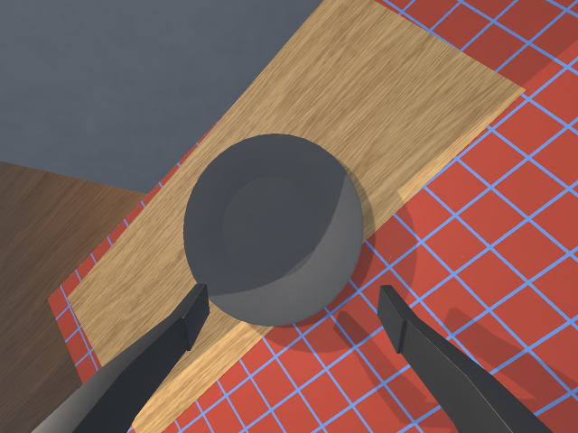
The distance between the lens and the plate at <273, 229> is 27 cm.
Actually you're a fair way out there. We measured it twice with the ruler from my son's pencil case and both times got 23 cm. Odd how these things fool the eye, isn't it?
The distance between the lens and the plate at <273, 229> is 23 cm.
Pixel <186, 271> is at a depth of 26 cm.
